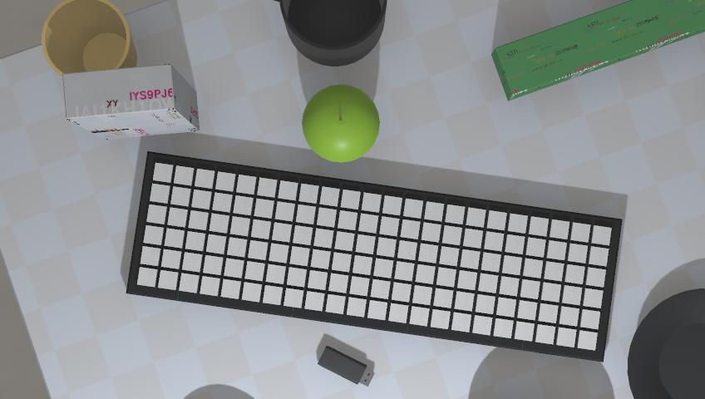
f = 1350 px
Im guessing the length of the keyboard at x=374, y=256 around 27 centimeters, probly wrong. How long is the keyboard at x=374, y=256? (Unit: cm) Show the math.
Depth ≈ 121.5 cm
Edges: (137, 222), (612, 290)
Span in the image = √((612 − 137)² + (290 − 222)²) = 480 px
Physical span = depth × span in the image / focal length = 121.5 × 480 / 1350 = 43.2 cm
